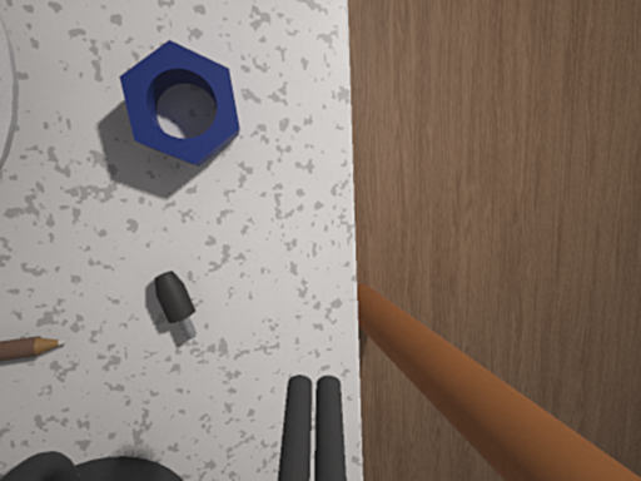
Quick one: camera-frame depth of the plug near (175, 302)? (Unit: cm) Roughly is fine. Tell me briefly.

Around 15 cm.

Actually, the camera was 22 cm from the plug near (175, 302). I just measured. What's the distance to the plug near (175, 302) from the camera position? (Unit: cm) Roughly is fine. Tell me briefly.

From what you told me, 22 cm.

